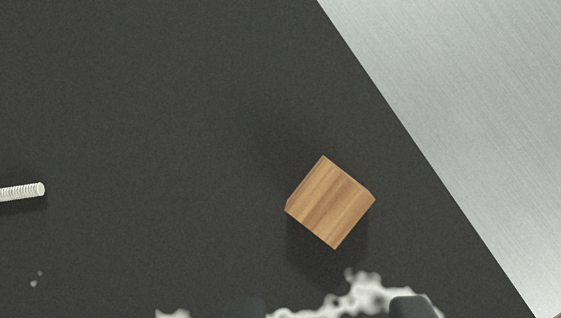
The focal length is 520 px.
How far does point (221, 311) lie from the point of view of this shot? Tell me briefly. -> The depth is 23.4 centimeters.
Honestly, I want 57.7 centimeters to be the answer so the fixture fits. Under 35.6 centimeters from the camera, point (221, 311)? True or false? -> true
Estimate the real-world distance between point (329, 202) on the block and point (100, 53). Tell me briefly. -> Approximately 11.9 centimeters.
